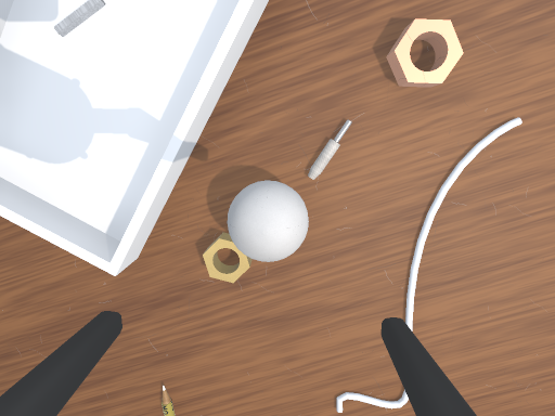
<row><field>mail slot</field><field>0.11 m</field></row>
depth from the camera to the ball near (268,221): 0.219 m.
